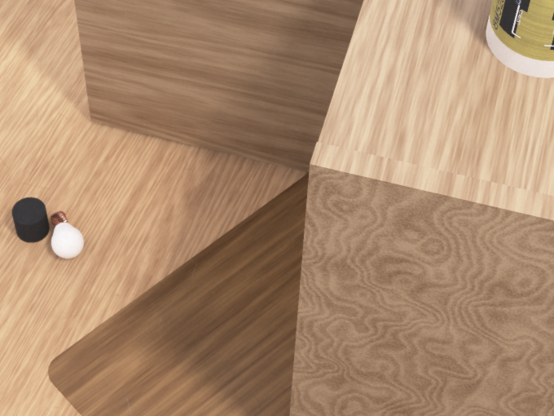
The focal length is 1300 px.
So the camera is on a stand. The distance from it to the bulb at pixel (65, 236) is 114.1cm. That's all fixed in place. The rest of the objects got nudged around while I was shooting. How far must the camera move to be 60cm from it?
54.1cm

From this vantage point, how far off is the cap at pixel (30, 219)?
115cm

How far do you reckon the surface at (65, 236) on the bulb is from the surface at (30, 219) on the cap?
3.7cm

